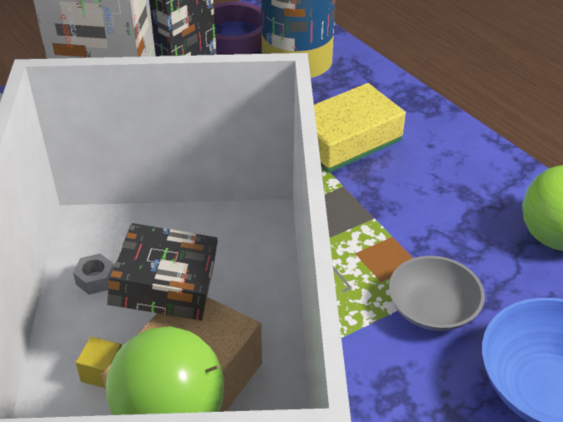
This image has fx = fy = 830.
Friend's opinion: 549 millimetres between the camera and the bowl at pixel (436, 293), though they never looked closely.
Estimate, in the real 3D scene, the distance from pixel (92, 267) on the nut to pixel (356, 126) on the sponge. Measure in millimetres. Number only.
311
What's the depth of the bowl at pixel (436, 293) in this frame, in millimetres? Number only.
758
